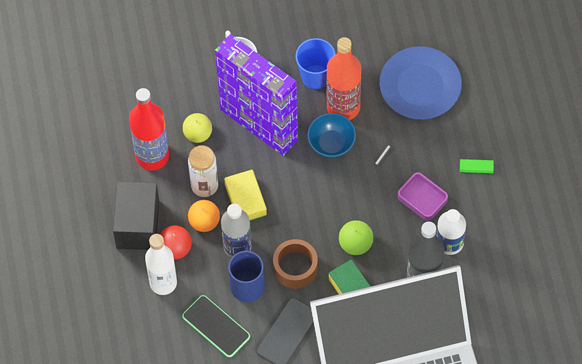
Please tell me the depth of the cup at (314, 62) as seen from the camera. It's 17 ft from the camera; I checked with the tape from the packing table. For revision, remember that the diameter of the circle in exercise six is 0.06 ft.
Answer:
17 ft
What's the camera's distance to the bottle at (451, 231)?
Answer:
approximately 16 ft
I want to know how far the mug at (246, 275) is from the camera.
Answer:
approximately 16 ft
